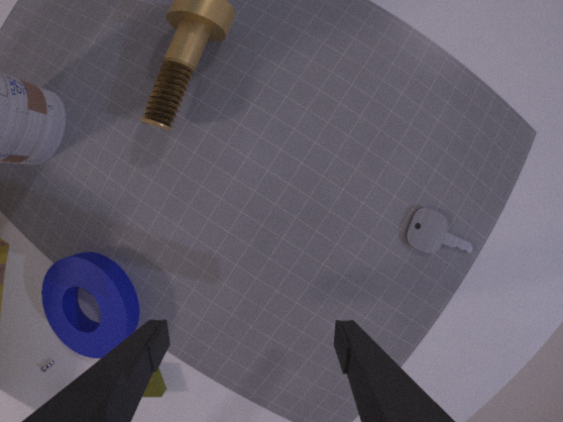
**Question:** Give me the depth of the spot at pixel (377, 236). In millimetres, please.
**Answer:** 189

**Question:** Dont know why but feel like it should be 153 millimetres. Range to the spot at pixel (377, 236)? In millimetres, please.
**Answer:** 189

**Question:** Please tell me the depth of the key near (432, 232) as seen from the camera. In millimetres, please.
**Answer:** 185

